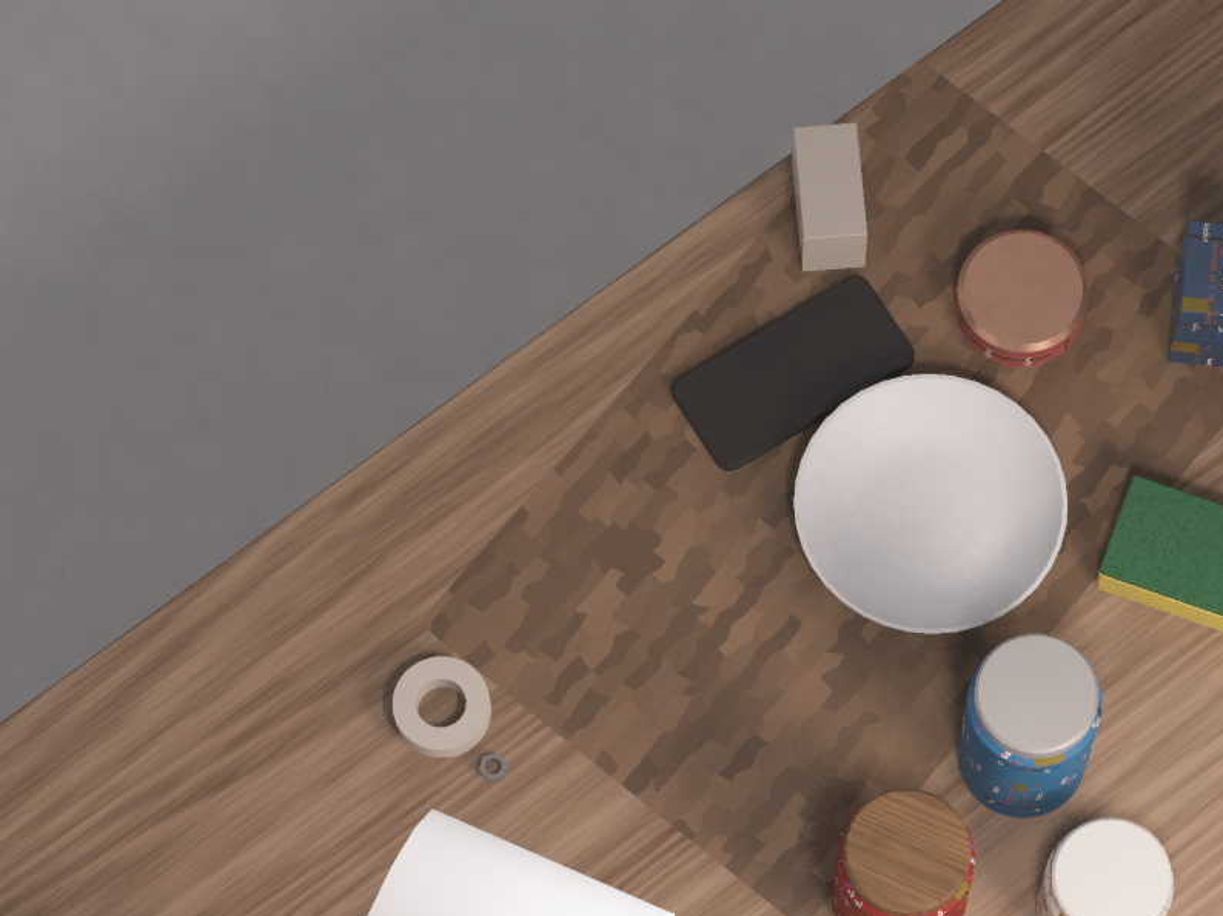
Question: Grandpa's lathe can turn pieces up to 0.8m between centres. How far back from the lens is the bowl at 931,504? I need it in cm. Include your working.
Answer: Real span ≈ 17.3 cm
Edges: (836, 409), (1024, 597)
Apparent span = √((1024 - 836)² + (597 - 409)²) = 266 px
Focal length ≈ 4370 px
Depth = focal length · real span / apparent span = 4370 · 17.3 / 266 = 284.2 cm
